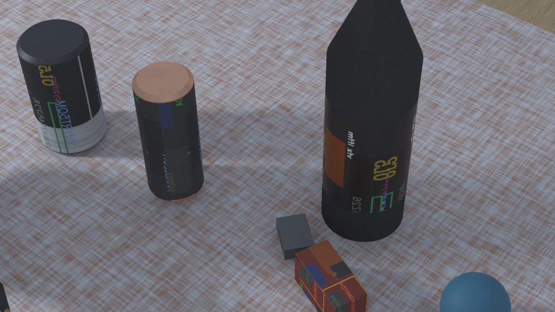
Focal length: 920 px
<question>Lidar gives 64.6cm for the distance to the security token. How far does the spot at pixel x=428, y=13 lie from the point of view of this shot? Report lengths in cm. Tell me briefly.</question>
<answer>Approximately 106.9cm.</answer>
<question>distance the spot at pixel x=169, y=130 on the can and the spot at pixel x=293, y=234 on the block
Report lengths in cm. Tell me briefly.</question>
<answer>Around 14.4cm.</answer>
